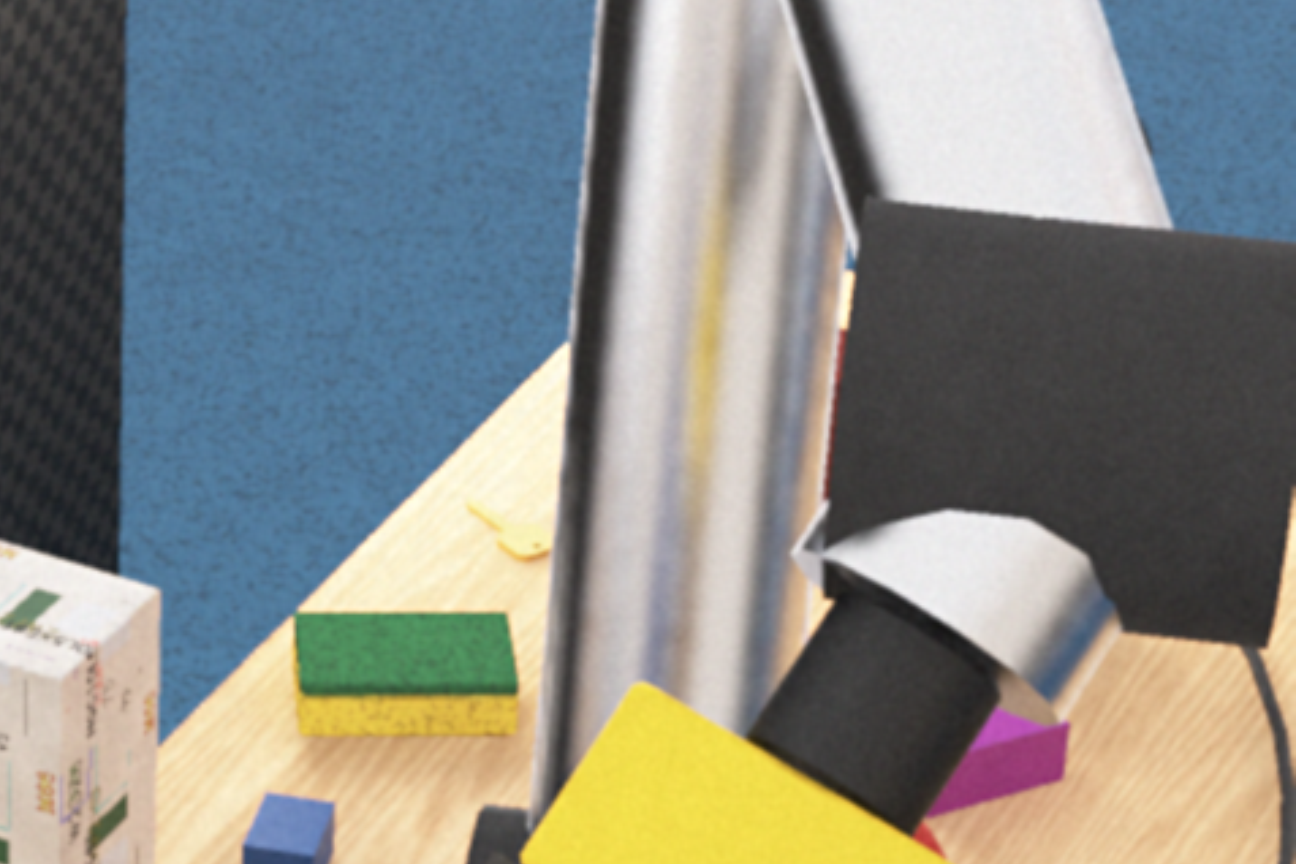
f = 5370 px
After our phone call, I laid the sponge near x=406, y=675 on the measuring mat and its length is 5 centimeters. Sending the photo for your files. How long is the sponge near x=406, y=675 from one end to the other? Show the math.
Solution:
Real size ~ 5.0 cm (from the question)
So the length is 5.0 cm.
